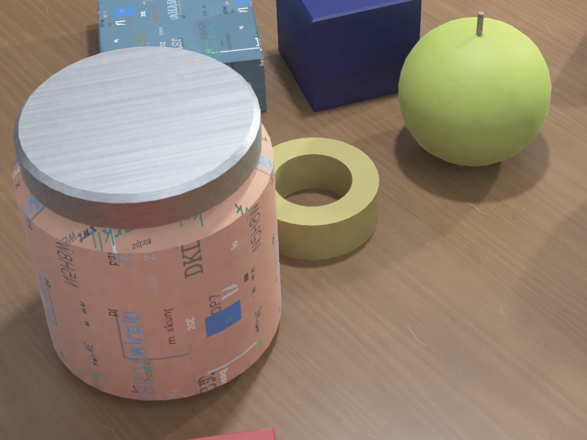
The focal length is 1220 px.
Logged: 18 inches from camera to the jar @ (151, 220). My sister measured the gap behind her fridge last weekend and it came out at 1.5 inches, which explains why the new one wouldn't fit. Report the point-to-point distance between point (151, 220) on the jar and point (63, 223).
I get 1.4 inches.

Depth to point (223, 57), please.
Depth: 25.7 inches.

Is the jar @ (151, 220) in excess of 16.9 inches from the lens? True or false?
true

